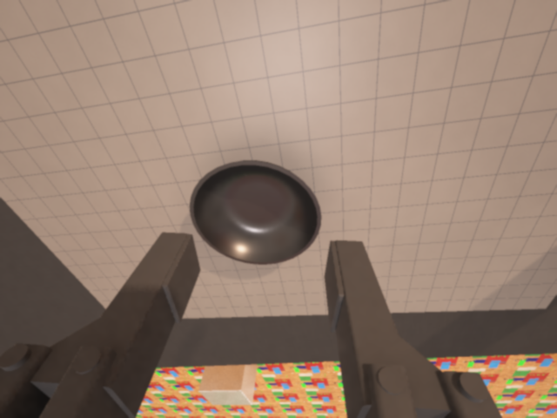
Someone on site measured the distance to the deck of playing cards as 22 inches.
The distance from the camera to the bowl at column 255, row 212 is 8.9 inches.
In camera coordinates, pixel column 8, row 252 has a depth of 11.3 inches.
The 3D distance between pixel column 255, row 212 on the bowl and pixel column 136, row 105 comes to 4.6 inches.
